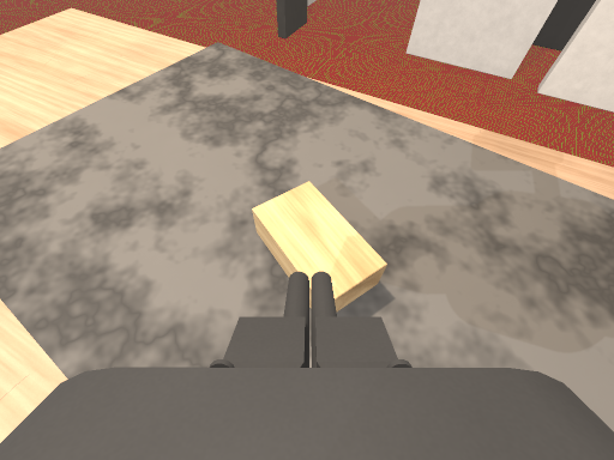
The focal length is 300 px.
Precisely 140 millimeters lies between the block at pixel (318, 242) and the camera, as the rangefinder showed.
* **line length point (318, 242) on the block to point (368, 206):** 56 millimeters
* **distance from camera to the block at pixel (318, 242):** 140 millimeters
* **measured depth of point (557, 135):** 1288 millimeters
